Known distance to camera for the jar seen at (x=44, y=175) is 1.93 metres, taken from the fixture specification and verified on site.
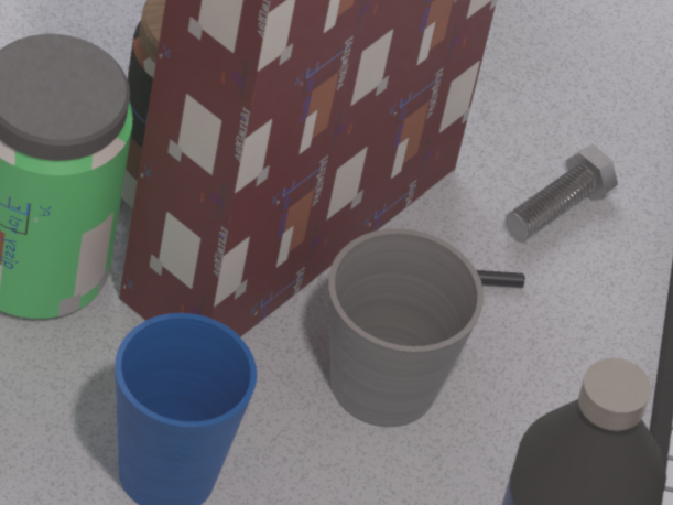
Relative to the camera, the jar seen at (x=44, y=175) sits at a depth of 1.93 metres.
